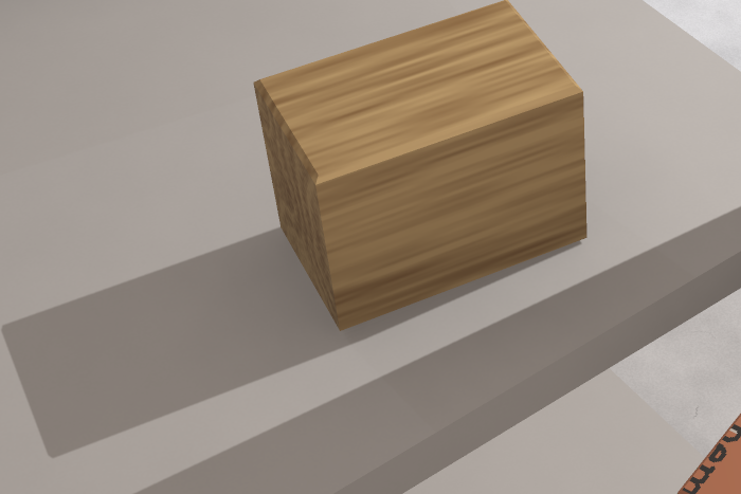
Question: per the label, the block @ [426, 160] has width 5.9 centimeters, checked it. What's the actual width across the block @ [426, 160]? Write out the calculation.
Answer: Real size ~ 5.9 cm, as given
Answer: 5.9 cm
